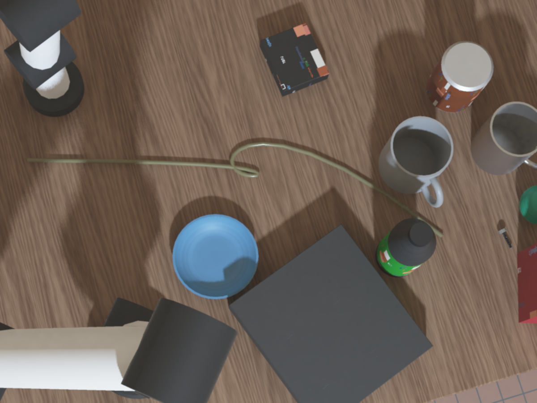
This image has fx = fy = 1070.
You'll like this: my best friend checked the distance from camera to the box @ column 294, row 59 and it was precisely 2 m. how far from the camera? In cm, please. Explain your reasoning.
Distance ≈ 200.0 cm (your figure)
There's nothing to calculate: the depth is 200.0 cm.
